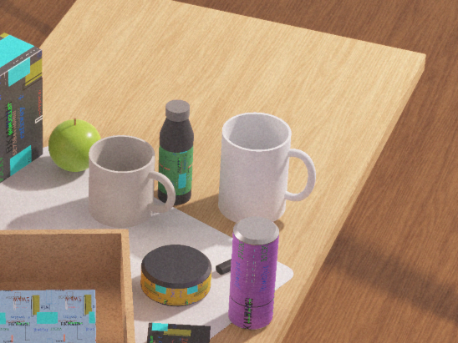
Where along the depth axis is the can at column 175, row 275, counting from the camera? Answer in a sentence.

Relative to the camera, the can at column 175, row 275 sits at a depth of 2.61m.

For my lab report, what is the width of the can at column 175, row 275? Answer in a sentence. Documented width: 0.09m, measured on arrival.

Measured across, the can at column 175, row 275 comes to 0.09m.

